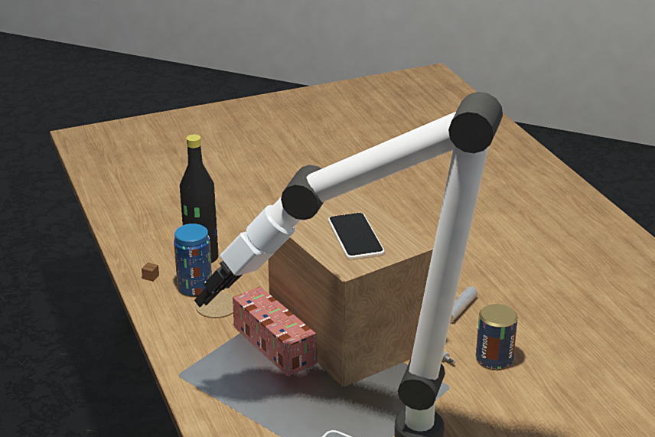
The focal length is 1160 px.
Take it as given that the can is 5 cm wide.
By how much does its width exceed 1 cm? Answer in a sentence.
That comes to 4 cm.

